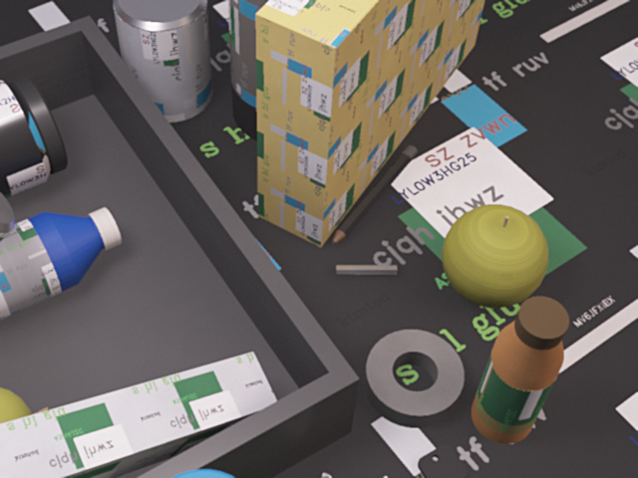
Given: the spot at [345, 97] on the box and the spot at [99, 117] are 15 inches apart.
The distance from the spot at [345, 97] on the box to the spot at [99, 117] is 15 inches.
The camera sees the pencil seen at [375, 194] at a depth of 42.4 inches.
